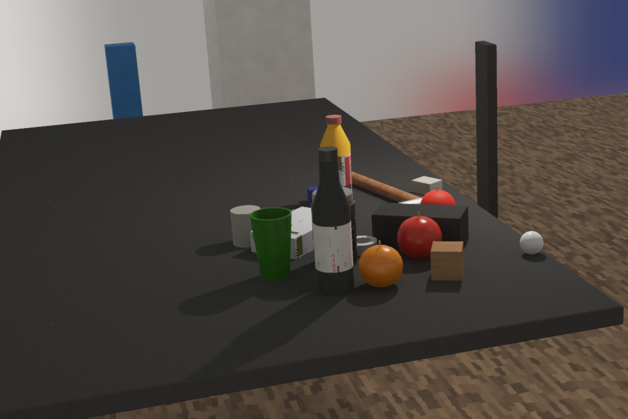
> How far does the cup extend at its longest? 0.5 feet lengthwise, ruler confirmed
0.5 feet.
